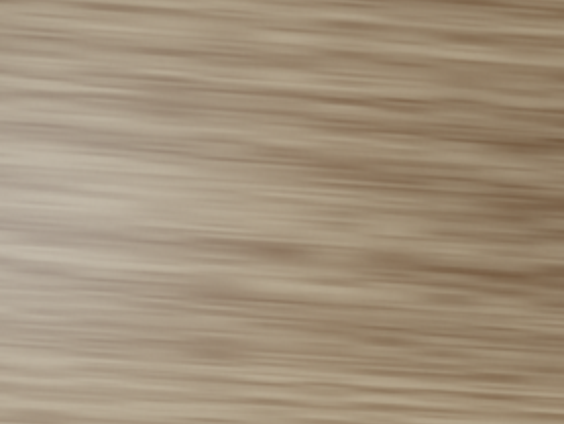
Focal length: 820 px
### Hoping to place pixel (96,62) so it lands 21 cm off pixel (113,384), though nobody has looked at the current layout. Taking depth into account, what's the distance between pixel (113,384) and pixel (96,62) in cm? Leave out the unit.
12.3

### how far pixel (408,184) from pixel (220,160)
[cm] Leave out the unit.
7.1

